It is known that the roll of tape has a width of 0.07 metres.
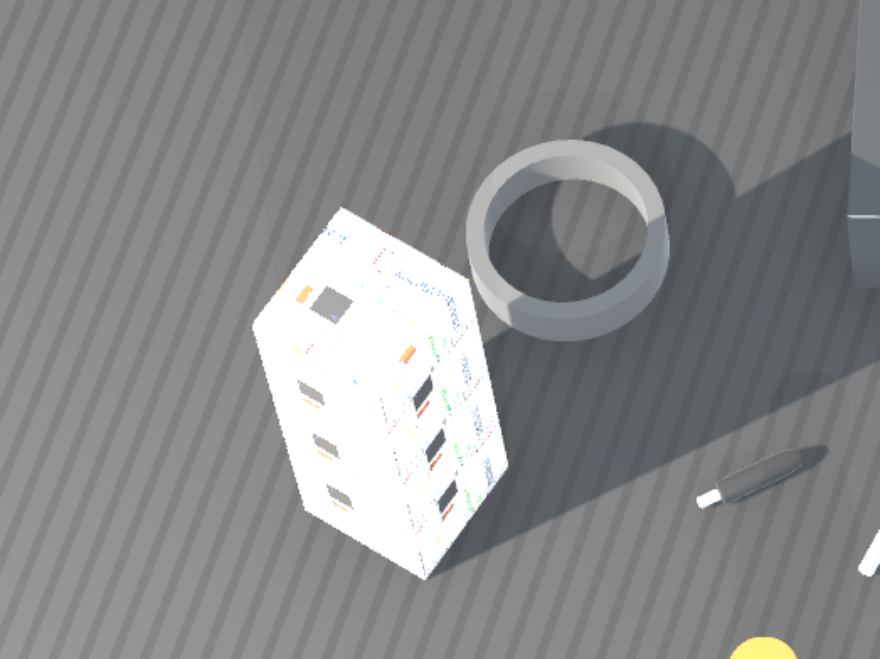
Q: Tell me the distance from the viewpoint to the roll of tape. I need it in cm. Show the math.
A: Real span ≈ 7.0 cm (given)
Edge pixels: (469, 260), (666, 221)
Apparent span = √((666 − 469)² + (260 − 221)²) = 201 px
Focal length ≈ 6330 px
Depth = focal length × real span ÷ apparent span = 6330 × 7.0 ÷ 201 = 220.4 cm
